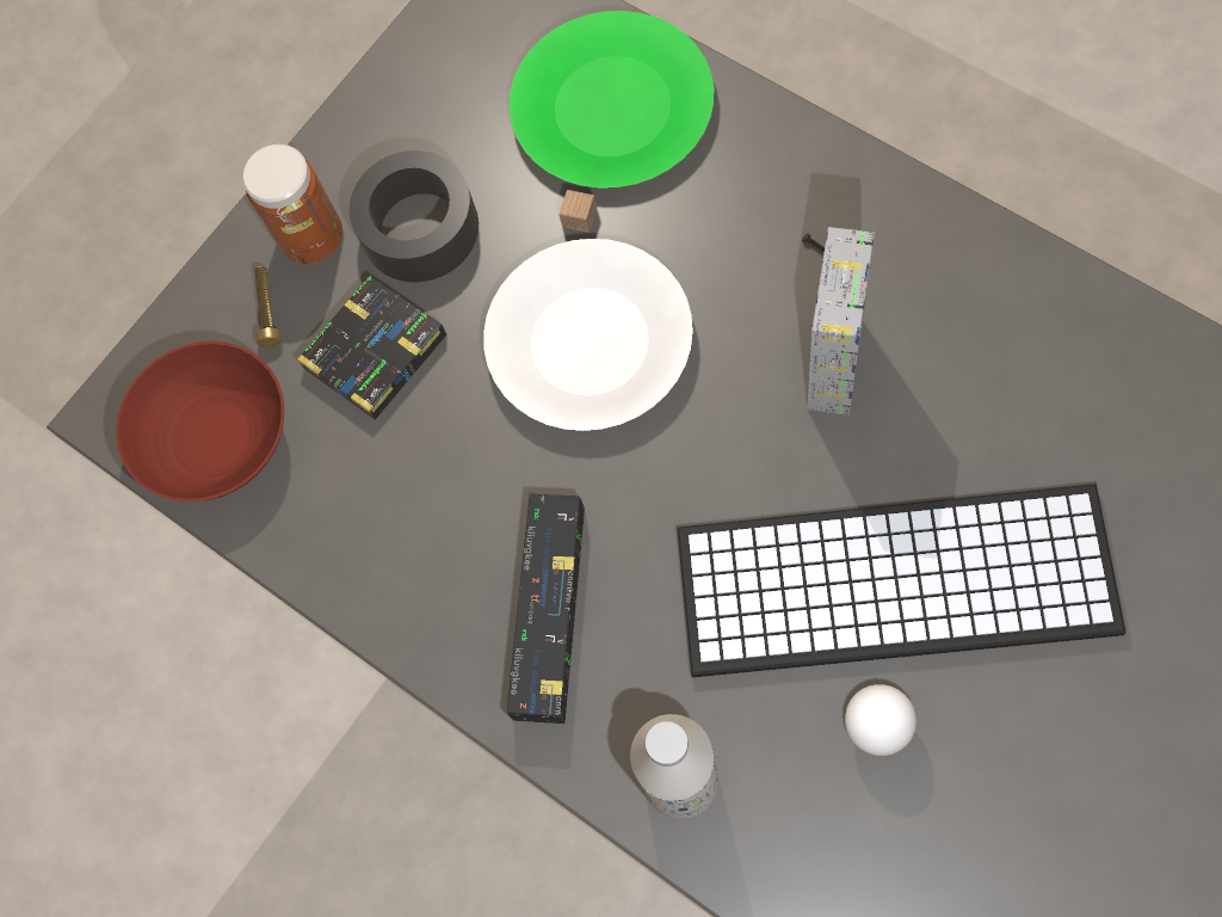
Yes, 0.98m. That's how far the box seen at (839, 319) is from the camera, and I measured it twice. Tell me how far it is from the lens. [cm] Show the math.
Depth = 98.0 cm (as stated)
No estimate is needed, so the answer is 98.0 cm.
